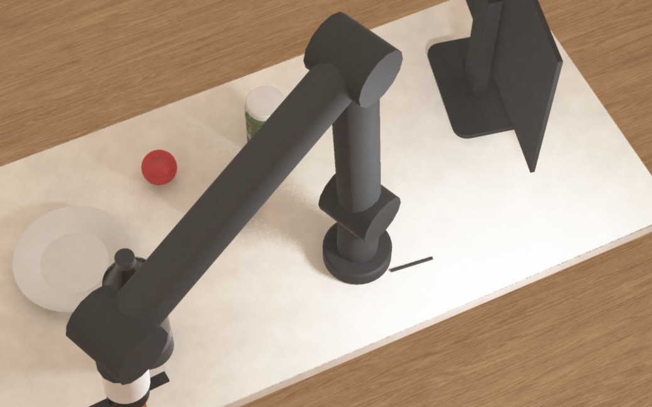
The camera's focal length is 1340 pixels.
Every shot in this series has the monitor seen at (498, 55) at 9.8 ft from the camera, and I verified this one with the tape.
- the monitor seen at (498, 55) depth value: 9.8 ft
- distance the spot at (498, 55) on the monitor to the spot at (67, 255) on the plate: 3.5 ft
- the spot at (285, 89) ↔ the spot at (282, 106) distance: 3.1 ft
